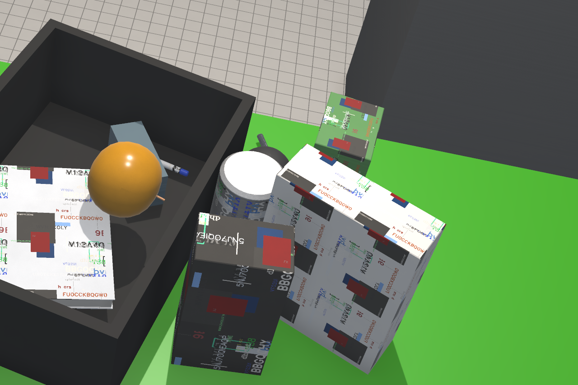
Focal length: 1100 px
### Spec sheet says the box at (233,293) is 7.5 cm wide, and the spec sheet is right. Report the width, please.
7.5 cm

